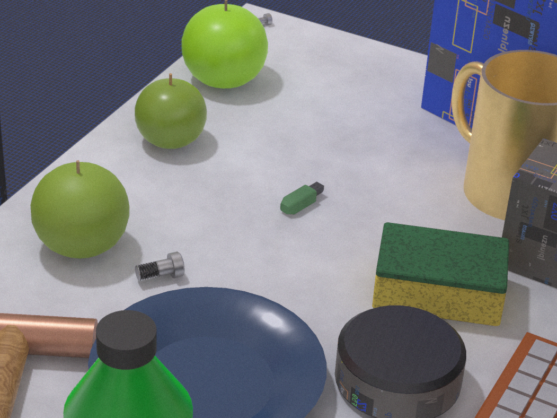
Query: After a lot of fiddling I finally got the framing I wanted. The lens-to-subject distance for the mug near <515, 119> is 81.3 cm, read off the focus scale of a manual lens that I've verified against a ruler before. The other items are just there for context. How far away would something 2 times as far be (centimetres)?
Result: 162.6 cm.
